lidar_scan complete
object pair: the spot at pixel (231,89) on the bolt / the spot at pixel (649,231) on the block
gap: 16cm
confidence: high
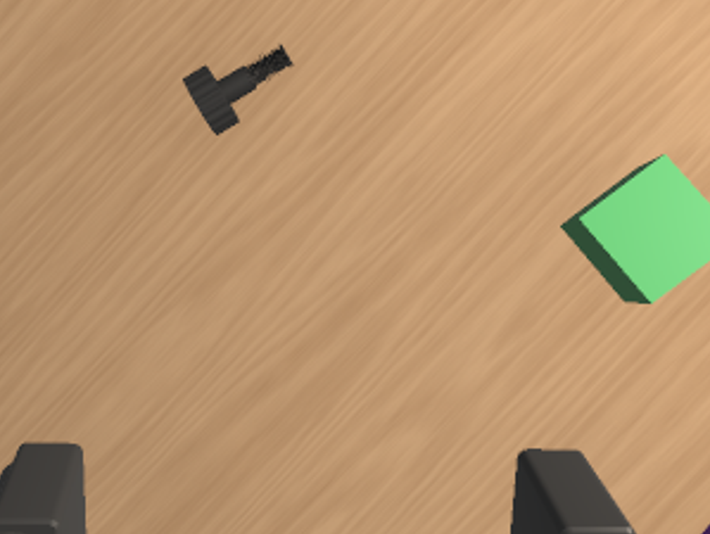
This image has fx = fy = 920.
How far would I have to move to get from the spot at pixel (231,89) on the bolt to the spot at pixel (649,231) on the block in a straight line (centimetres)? 16cm
